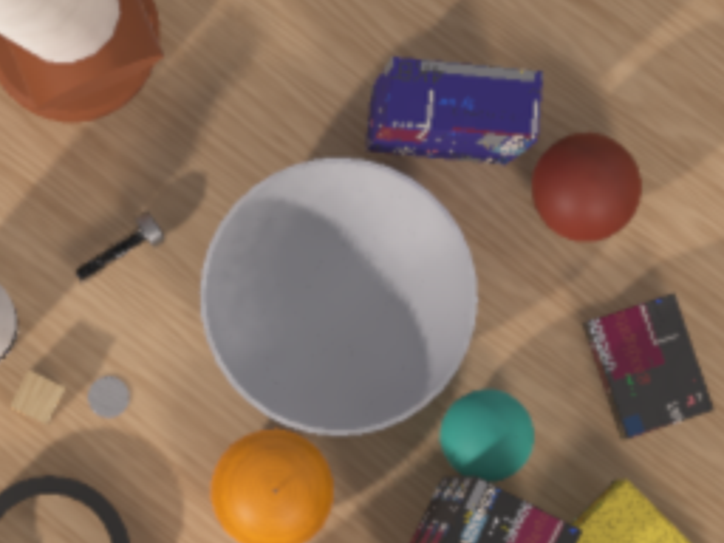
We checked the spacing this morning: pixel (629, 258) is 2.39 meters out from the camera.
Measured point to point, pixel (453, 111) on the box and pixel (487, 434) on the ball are 0.23 meters apart.
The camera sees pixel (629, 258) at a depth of 2.39 meters.
